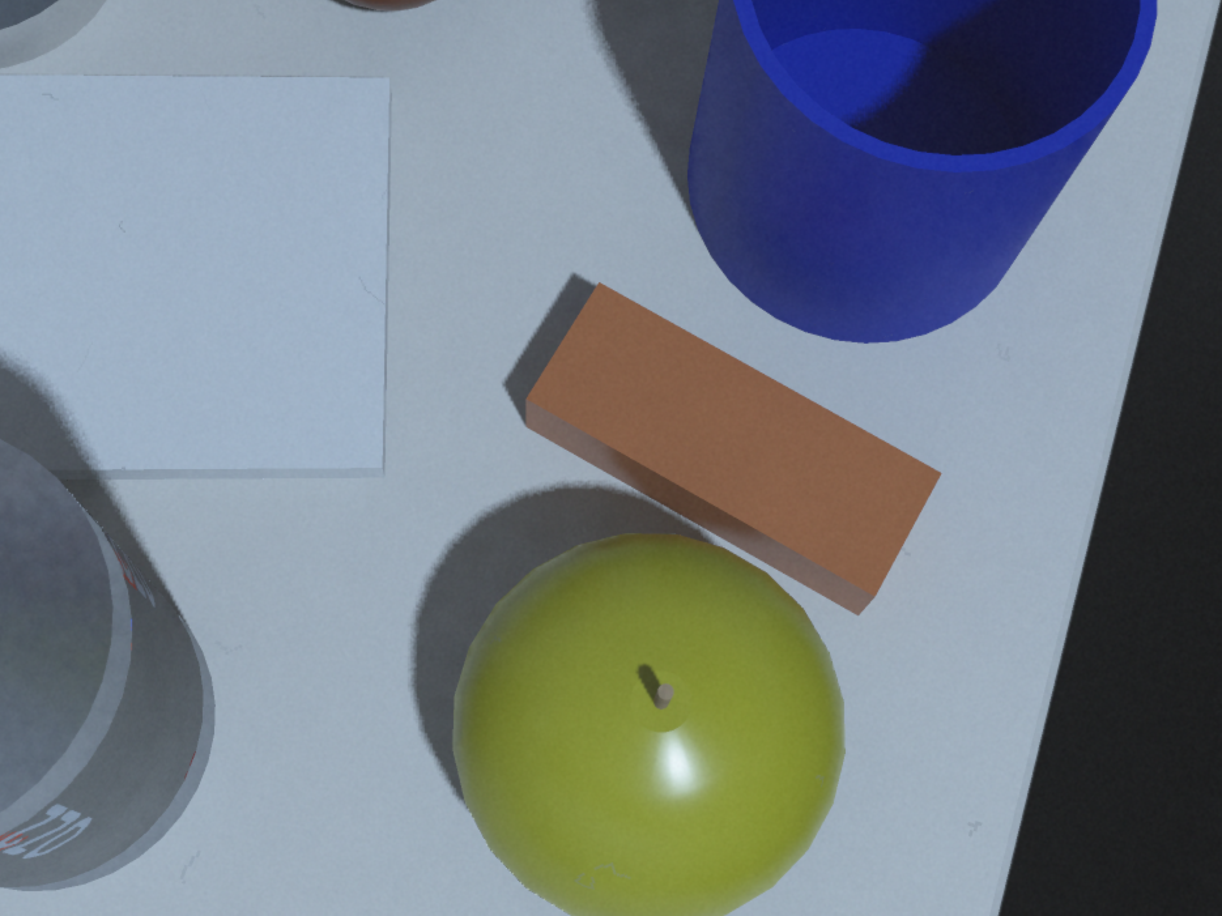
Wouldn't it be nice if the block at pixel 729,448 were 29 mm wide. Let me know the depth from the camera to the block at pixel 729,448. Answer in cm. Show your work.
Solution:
Actual size ~ 3.2 cm
Edge pixels: (689, 518), (769, 376)
Size in pixels = sqrt((769 - 689)**2 + (518 - 376)**2) = 163 px
Focal length ~ 1910 px
Depth = focal length * actual size / size in pixels = 1910 * 3.2 / 163 = 37.5 cm
